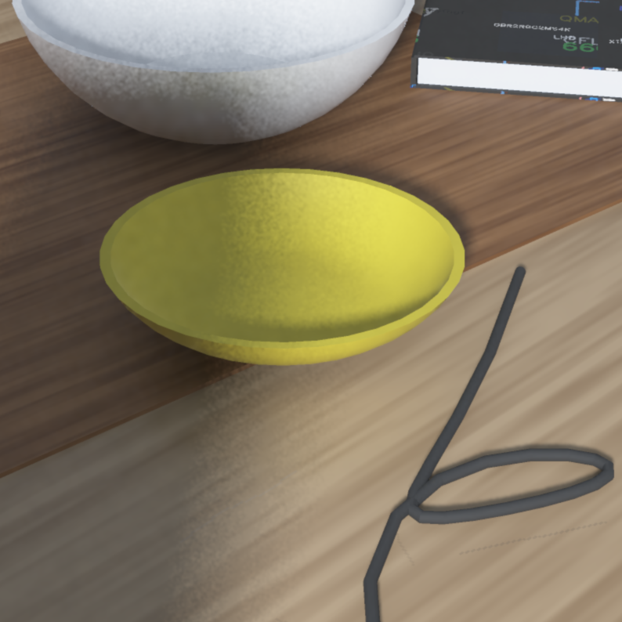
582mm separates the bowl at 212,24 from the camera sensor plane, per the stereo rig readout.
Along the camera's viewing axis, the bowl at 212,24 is 582mm out.
